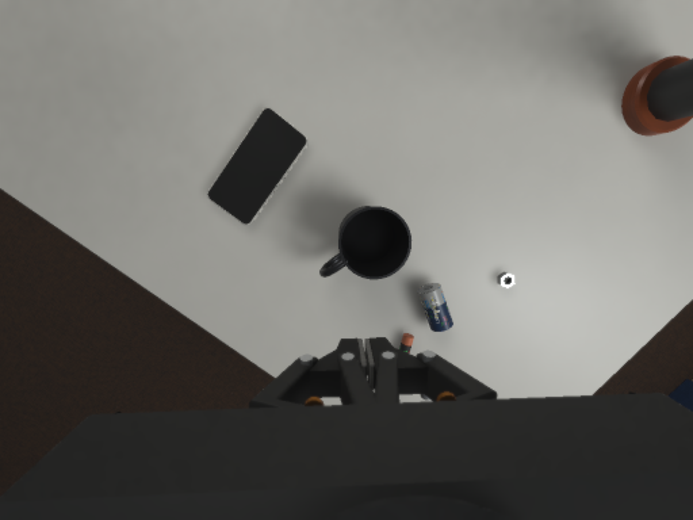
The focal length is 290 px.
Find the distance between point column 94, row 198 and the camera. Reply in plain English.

0.384 m or so.

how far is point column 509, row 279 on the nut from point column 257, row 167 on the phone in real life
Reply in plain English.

My estimate is 0.385 m.

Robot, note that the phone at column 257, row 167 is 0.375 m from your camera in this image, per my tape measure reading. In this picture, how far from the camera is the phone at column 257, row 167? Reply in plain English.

That's given as 0.375 m.

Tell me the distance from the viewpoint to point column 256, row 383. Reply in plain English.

That's 1.104 m.

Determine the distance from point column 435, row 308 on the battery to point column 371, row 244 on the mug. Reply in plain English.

I get 0.123 m.

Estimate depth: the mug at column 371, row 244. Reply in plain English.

It's 0.403 m away.

